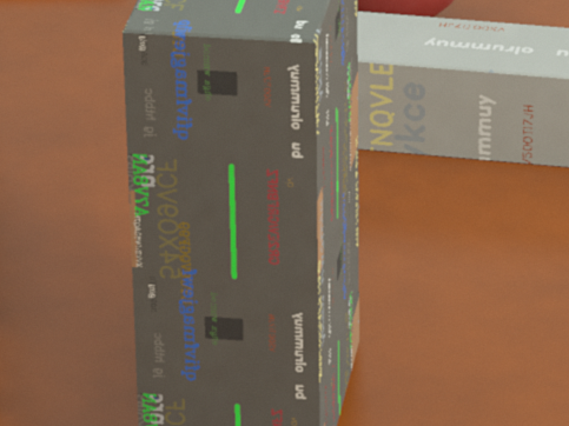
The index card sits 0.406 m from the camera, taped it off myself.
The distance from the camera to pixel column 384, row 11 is 1.401 m.
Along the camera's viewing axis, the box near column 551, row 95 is 1.297 m out.
